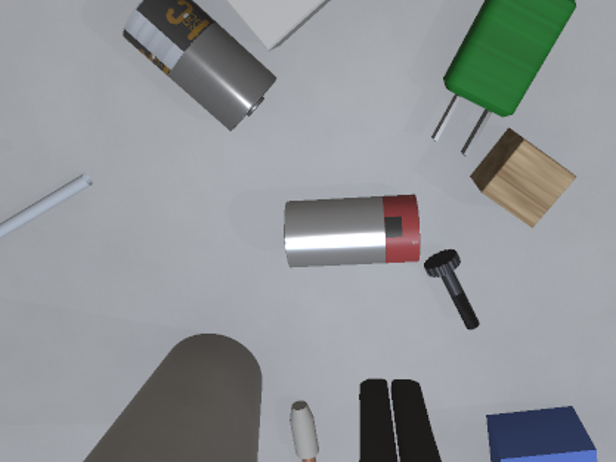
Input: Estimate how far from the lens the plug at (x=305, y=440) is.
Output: Estimated at 0.277 meters.
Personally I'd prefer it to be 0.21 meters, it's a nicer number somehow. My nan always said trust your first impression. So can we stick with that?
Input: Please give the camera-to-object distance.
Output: It's about 0.277 meters away.
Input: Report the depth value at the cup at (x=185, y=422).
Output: 0.205 meters.
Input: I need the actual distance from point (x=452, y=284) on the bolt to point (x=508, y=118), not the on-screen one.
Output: Roughly 0.068 meters.
